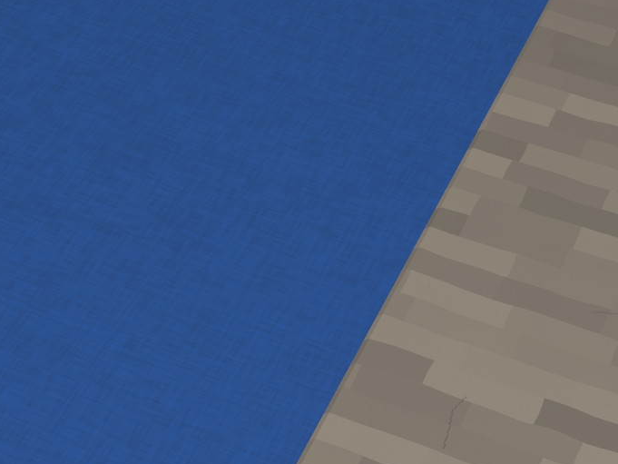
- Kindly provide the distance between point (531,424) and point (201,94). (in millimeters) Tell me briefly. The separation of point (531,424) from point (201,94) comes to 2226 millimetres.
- The segment joining point (531,424) and point (201,94) has a length of 2226 millimetres.
